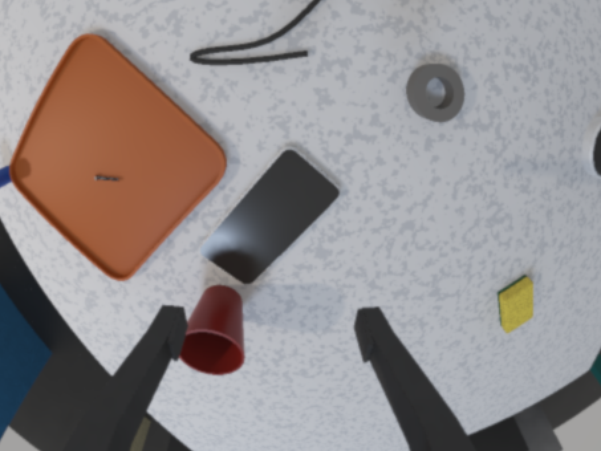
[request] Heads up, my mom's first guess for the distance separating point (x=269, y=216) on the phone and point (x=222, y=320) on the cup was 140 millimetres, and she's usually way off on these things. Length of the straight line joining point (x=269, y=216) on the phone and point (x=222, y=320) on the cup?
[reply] 119 millimetres
